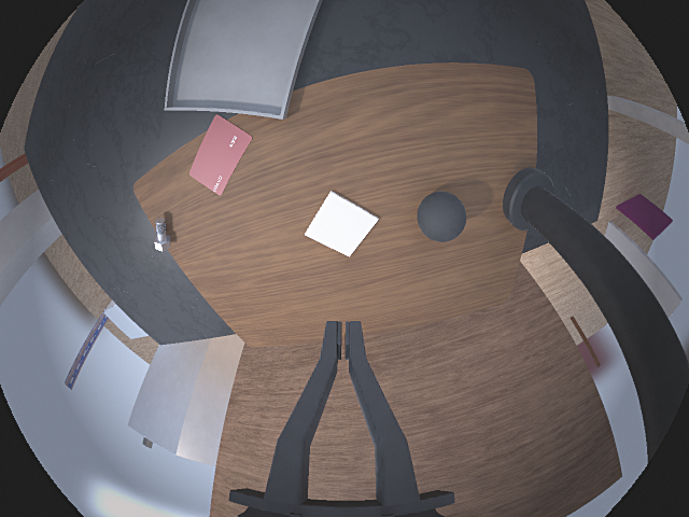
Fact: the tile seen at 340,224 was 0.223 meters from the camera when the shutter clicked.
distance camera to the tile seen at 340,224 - 0.223 meters
